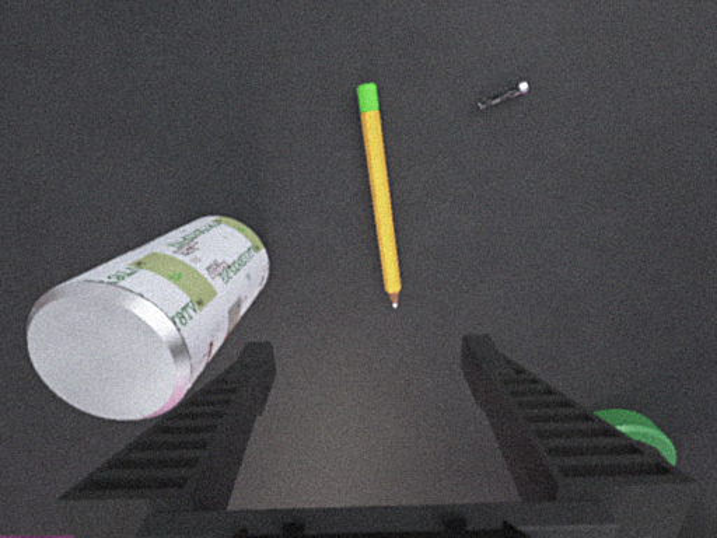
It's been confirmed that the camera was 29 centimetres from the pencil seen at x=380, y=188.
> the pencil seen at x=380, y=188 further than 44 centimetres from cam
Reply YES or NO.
NO.
